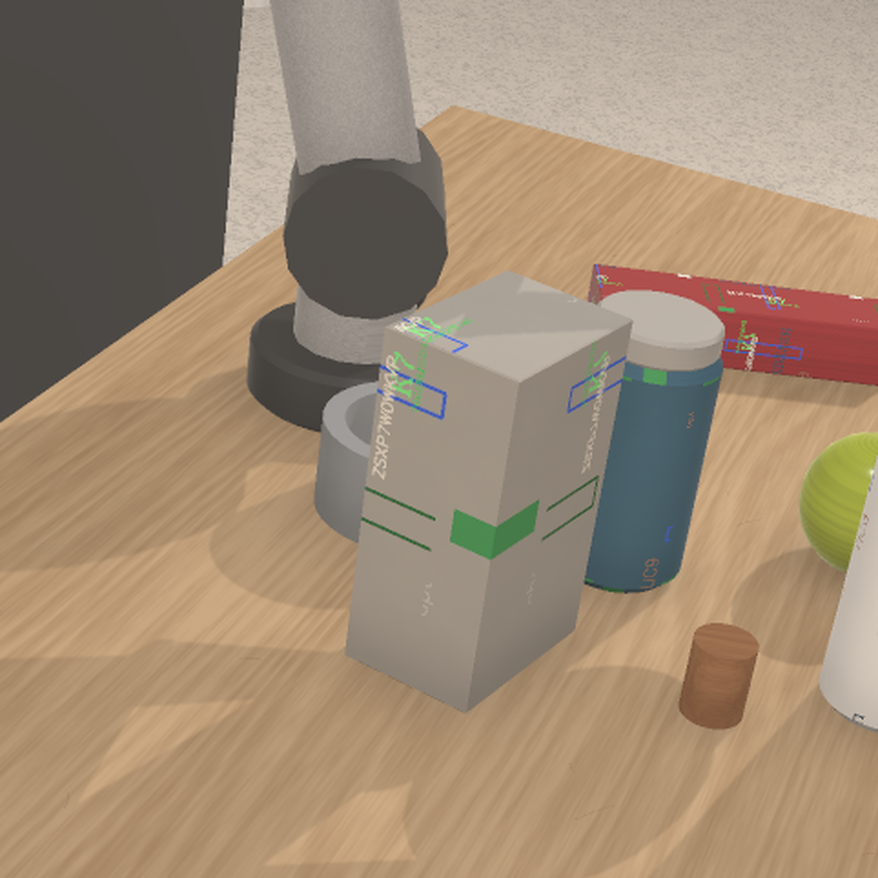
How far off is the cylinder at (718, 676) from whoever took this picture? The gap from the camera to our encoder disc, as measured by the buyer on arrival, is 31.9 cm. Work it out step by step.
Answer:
Physical size ≈ 4.8 cm
Endpoints: (706, 727), (730, 624)
Apparent size = sqrt((730 - 706)^2 + (727 - 624)^2) = 106 px
Focal length ≈ 2040 px
Depth = focal length * physical size / apparent size = 2040 * 4.8 / 106 = 92.4 cm
